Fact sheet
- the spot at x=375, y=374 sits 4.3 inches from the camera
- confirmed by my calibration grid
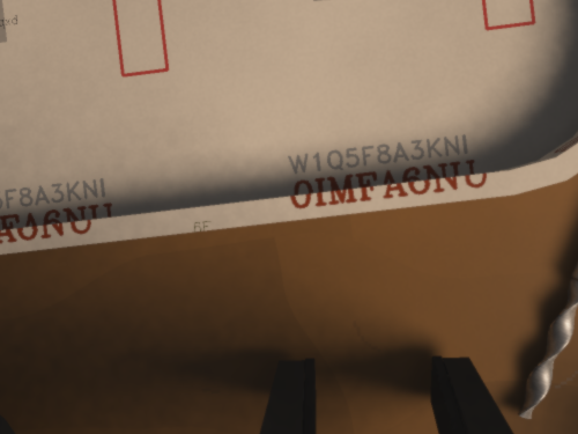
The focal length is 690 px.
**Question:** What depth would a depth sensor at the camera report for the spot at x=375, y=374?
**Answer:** 4.3 inches

